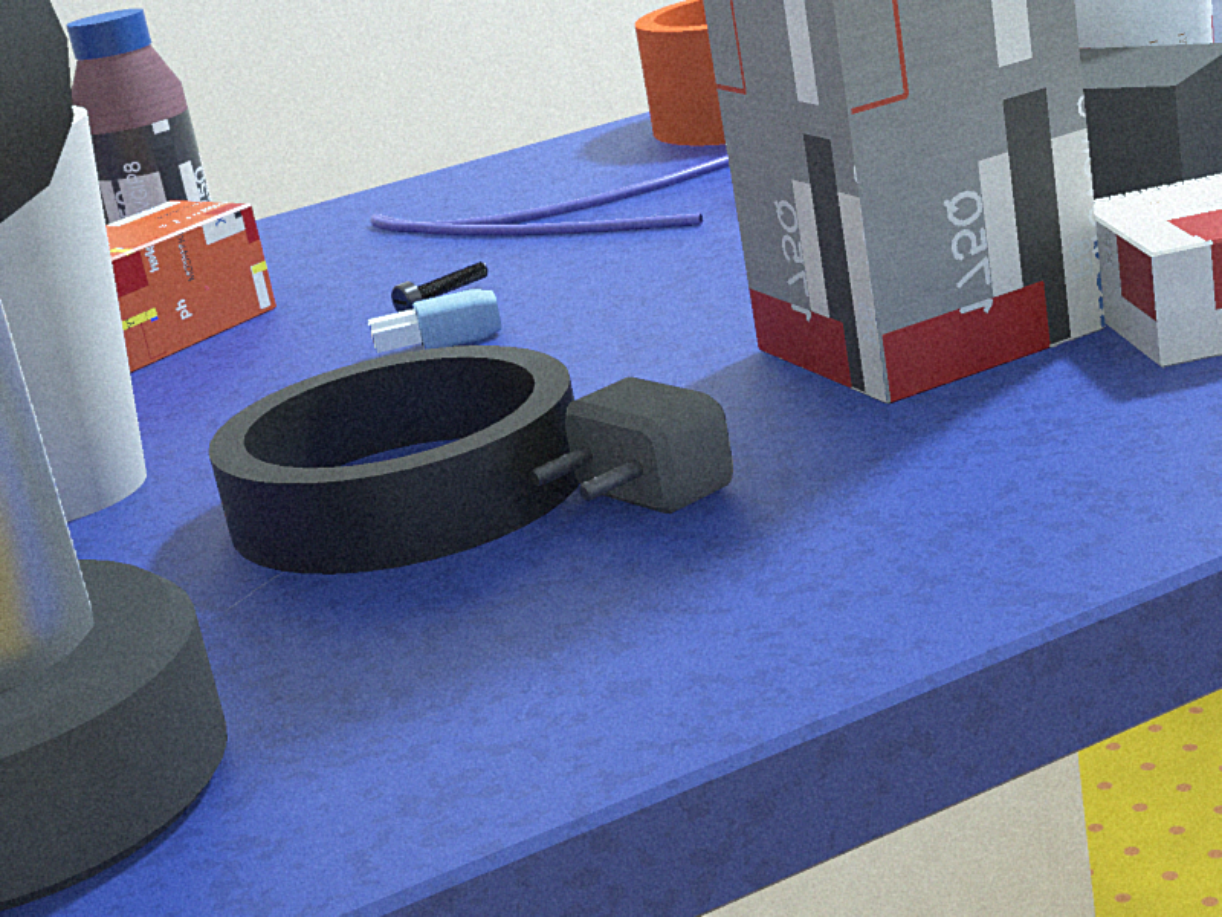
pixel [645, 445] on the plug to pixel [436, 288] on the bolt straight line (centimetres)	23
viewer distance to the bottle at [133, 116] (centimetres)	78
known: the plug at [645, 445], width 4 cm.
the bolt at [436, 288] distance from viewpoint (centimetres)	65
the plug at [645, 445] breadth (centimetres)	4
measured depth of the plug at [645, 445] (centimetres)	46
